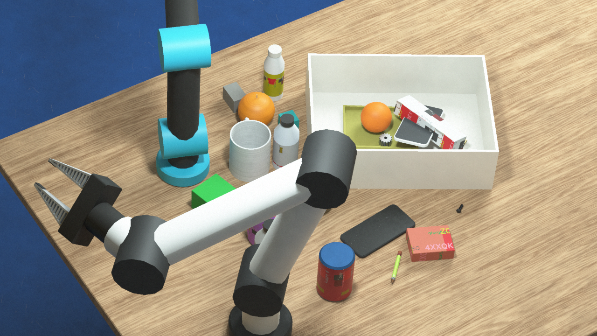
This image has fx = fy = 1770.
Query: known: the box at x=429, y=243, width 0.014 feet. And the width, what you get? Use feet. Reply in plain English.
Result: About 0.3 feet, going by the photo. Is 0.014 feet a typo?
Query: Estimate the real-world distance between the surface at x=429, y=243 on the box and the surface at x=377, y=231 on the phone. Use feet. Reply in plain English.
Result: Just about 0.4 feet.
